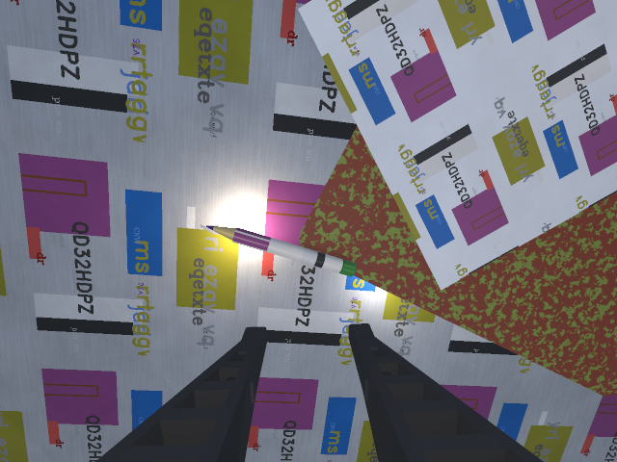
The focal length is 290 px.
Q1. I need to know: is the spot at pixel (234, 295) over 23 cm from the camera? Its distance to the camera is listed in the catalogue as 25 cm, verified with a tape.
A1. yep

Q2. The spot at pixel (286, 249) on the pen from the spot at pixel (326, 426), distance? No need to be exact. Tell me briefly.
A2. 19 cm

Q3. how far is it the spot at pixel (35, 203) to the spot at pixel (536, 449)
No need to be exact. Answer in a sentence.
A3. It comes to 53 cm.

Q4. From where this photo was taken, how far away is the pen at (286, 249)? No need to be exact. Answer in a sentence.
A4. That's 23 cm.

